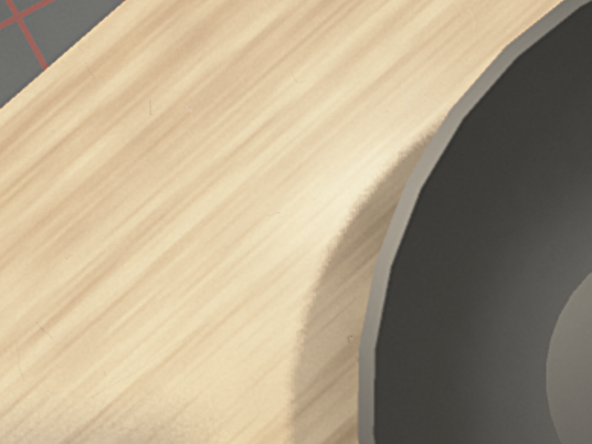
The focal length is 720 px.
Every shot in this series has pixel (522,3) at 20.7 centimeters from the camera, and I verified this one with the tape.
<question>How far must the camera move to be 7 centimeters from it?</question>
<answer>13.7 centimeters.</answer>
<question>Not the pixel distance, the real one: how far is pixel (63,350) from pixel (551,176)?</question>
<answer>About 13.6 centimeters.</answer>
